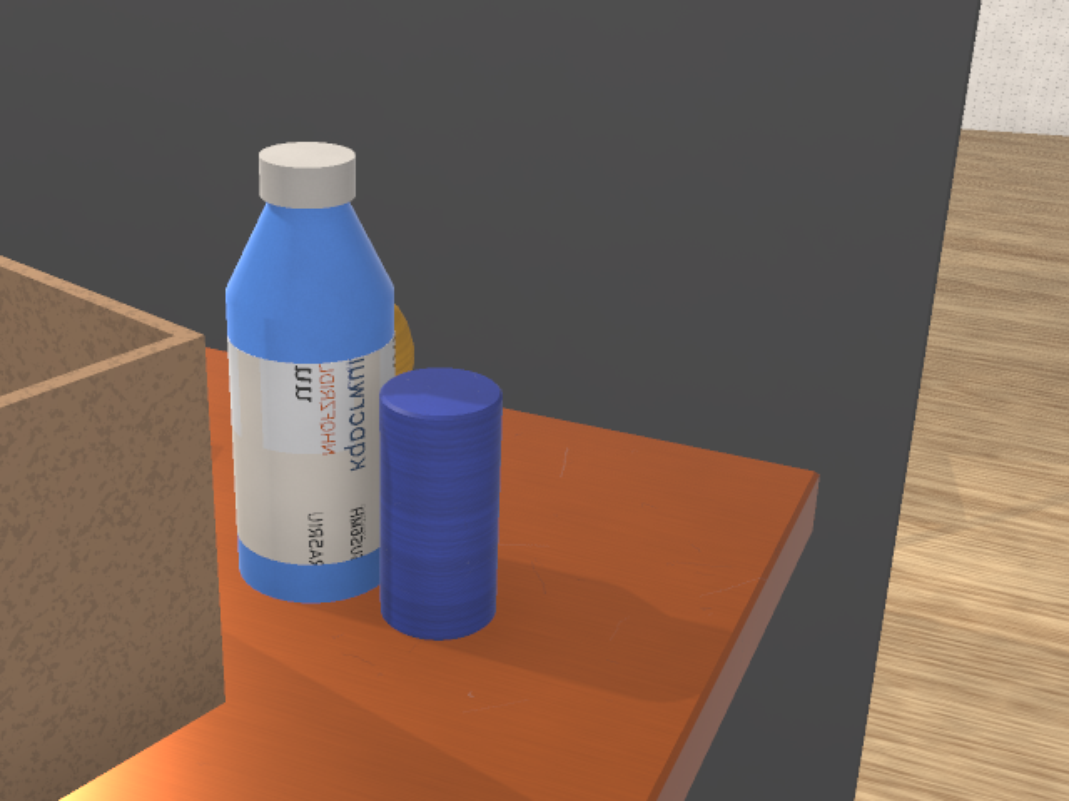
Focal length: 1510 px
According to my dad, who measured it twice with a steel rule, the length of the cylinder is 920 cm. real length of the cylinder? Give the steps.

920 cm can't be right, so I'll go by the picture.
Distance ≈ 48.7 cm
Opposite edges: (440, 367), (440, 639)
Size in pixels = 639 - 367 = 272 px
Real size = distance × size in pixels / focal length = 48.7 × 272 / 1510 = 8.8 cm
